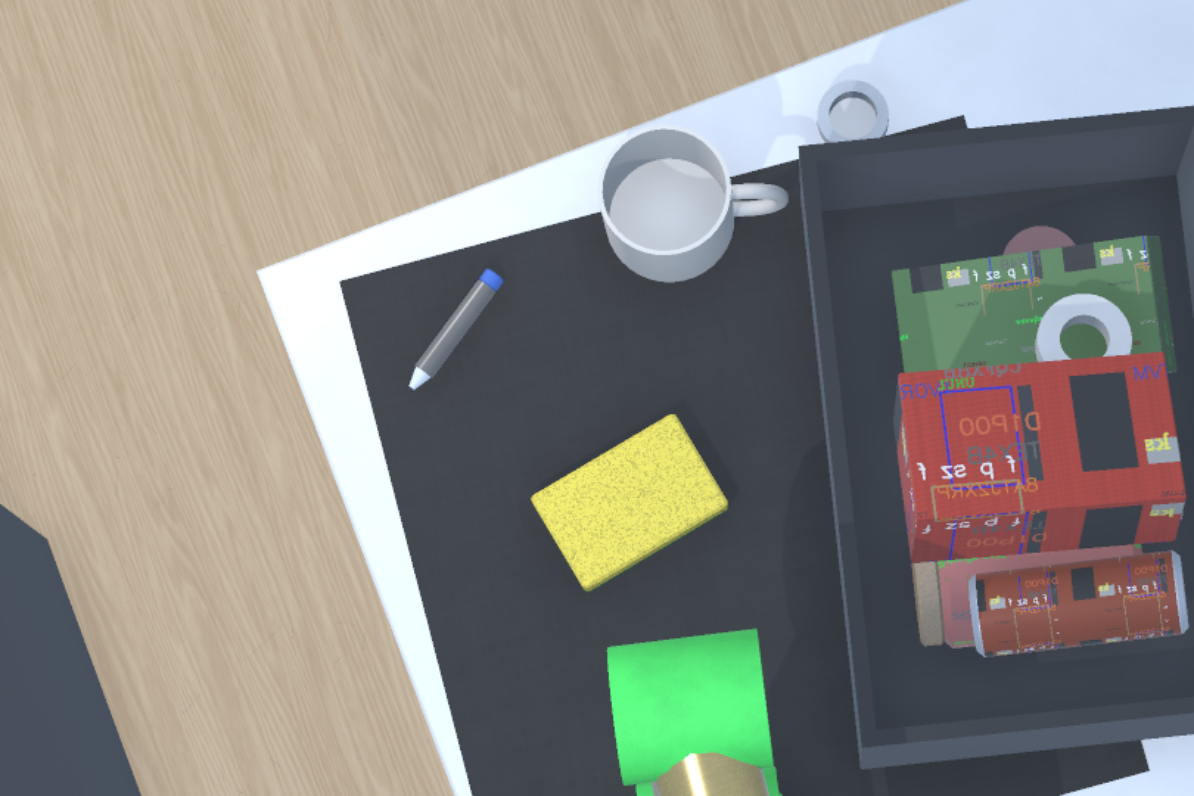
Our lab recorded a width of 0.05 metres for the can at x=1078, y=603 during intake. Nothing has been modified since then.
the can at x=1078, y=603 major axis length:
0.13 metres.
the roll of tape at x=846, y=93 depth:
2.94 metres.
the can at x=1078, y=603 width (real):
0.05 metres.
